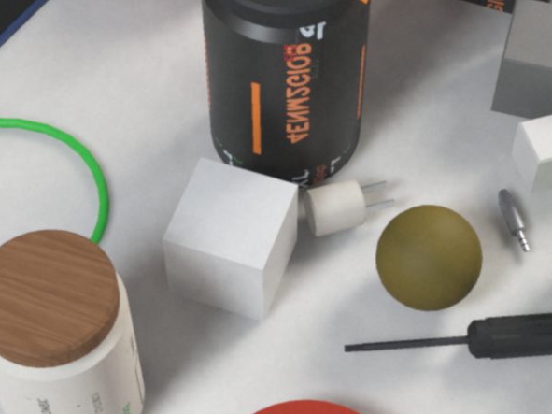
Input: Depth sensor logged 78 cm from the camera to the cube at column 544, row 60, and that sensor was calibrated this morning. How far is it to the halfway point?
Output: 39 cm.
